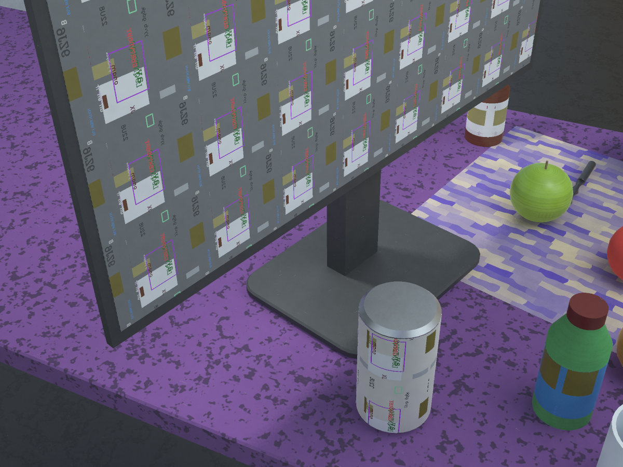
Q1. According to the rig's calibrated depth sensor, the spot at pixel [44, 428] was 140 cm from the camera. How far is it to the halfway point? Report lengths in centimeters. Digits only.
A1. 70

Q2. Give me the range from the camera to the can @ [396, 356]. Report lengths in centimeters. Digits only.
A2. 53.6

